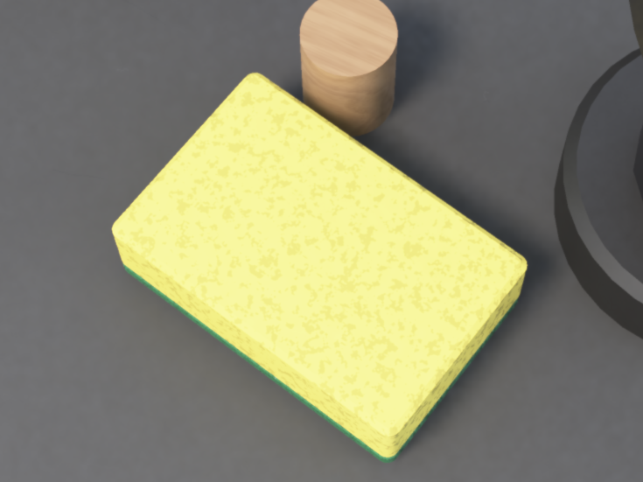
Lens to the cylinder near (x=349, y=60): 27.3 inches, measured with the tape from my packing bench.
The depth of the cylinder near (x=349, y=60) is 27.3 inches.
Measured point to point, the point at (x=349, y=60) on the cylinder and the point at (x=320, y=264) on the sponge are 3.3 inches apart.
